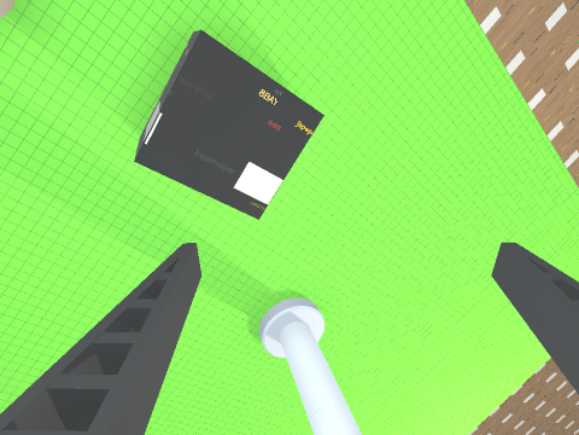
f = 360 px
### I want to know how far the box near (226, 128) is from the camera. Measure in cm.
approximately 28.9 cm

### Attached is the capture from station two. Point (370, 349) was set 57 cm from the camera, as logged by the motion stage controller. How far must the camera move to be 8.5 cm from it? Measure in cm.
48.5 cm

